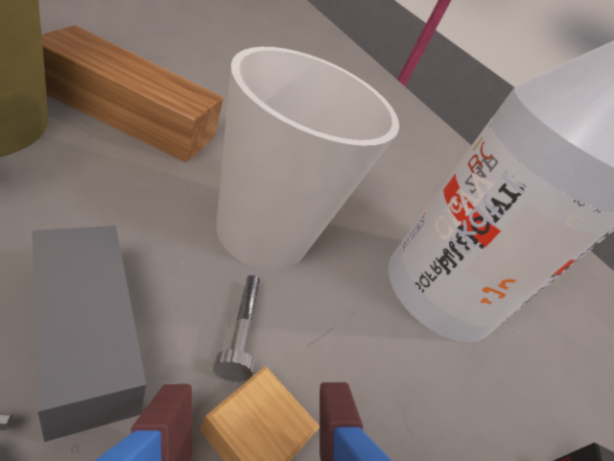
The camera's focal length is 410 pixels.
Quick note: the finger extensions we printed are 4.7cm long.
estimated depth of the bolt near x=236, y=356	14.3cm
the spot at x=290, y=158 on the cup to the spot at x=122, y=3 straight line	30.4cm
